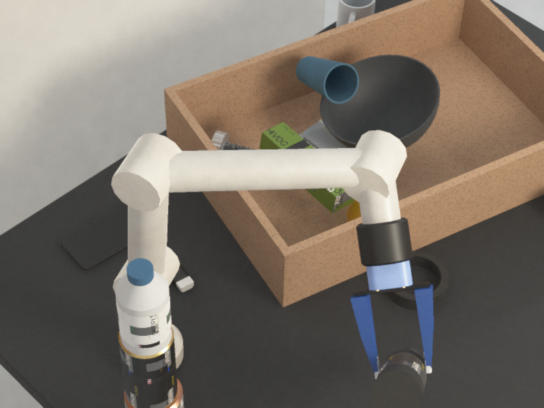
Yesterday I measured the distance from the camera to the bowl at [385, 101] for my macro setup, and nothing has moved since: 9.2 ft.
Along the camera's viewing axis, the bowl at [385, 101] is 9.2 ft out.
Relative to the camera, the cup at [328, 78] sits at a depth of 9 ft.
